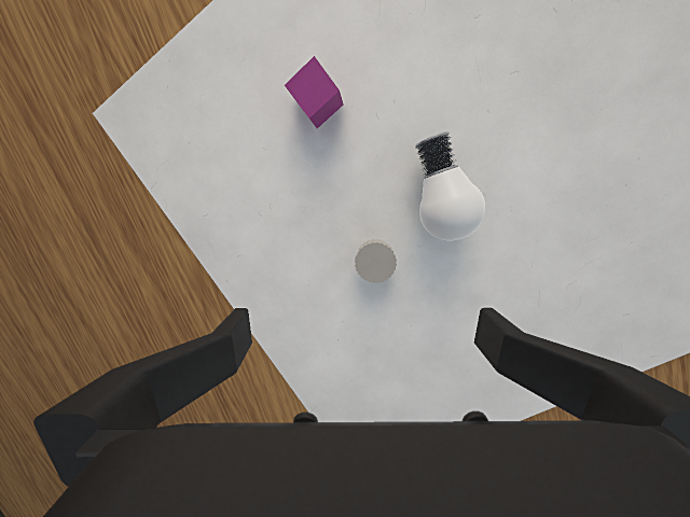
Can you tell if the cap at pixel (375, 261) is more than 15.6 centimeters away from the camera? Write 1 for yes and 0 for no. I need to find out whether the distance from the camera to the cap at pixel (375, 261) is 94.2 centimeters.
1
